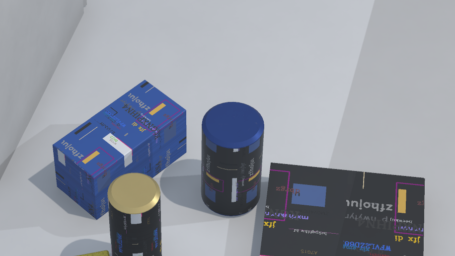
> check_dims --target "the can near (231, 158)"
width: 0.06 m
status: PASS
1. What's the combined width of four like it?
0.24 m.
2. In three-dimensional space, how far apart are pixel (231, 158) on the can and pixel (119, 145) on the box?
0.12 m.
